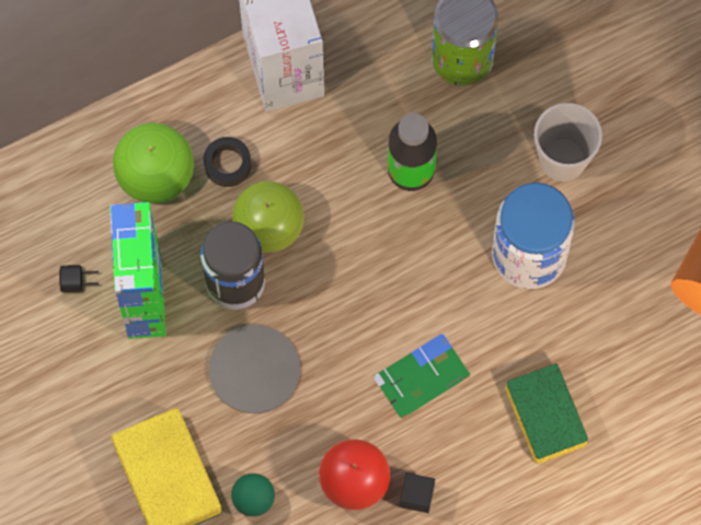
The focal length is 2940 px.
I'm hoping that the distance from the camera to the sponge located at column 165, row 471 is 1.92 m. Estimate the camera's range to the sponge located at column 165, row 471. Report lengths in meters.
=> 2.96
